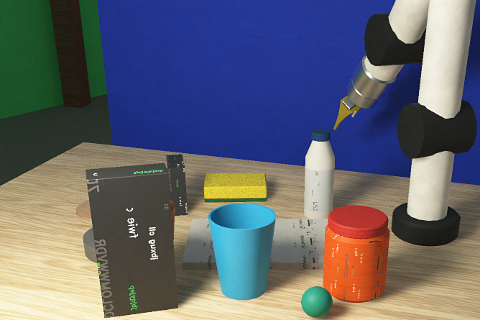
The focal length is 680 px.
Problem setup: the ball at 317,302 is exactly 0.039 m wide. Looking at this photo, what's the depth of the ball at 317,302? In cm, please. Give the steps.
Actual size ≈ 3.9 cm (as stated)
Edge pixels: (301, 302), (332, 302)
Size in pixels = 332 - 301 = 31 px
Depth = focal length · actual size / size in pixels = 680 · 3.9 / 31 = 85.5 cm
